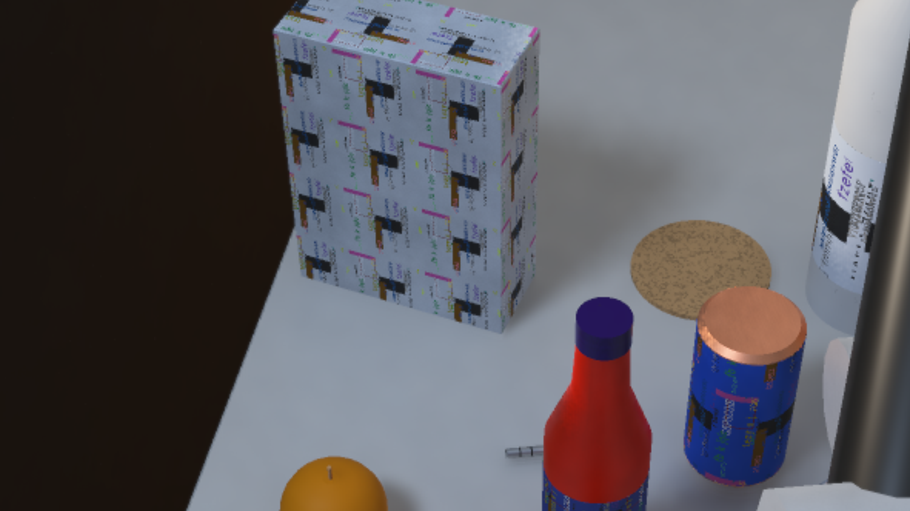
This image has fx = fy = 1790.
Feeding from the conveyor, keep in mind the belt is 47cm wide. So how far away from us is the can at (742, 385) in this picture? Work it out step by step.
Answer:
Actual span ~ 6.4 cm
Edge pixels: (690, 380), (795, 392)
Span in pixels = sqrt((795 - 690)**2 + (392 - 380)**2) = 106 px
Depth = focal length * actual span / span in pixels = 1790 * 6.4 / 106 = 108.1 cm
